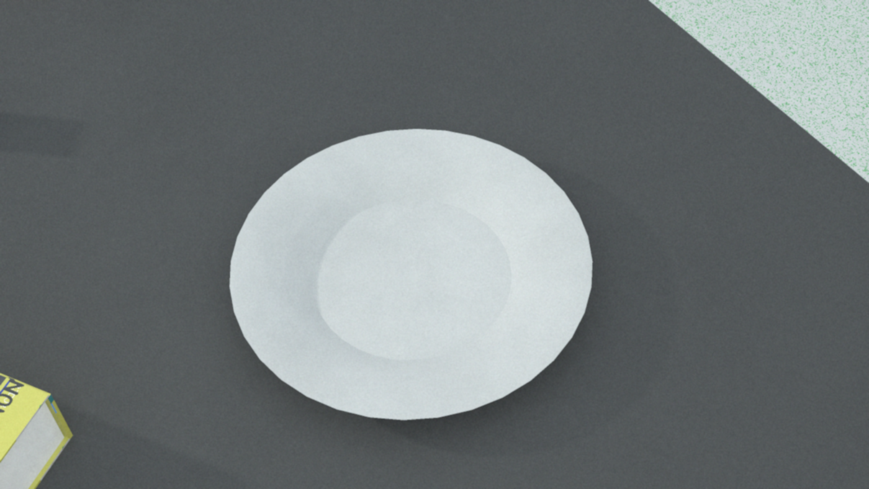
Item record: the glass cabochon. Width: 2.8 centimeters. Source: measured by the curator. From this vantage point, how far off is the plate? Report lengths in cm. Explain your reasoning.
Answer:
Real span ~ 15.0 cm
Opposite edges: (229, 287), (592, 261)
Apparent span = sqrt((592 - 229)**2 + (287 - 261)**2) = 364 px
Focal length ~ 1240 px
Depth = focal length * real span / apparent span = 1240 * 15.0 / 364 = 51.1 cm
